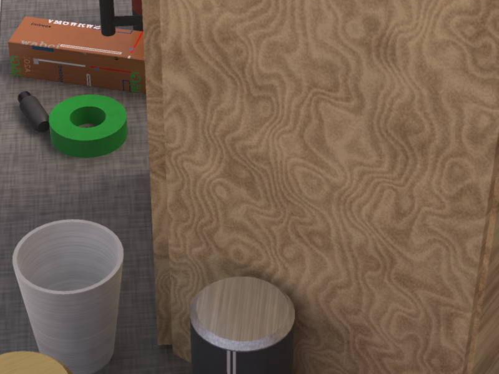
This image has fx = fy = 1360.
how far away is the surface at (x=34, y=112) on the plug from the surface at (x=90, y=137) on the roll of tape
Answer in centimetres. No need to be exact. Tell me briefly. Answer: Around 7 centimetres, point to point.
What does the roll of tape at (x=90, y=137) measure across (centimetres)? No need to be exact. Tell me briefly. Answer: My estimate is 7 centimetres.
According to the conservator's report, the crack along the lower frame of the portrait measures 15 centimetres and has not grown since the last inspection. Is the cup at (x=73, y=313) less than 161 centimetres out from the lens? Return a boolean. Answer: true
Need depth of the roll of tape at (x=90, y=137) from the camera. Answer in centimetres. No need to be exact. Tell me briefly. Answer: The depth is 117 centimetres.
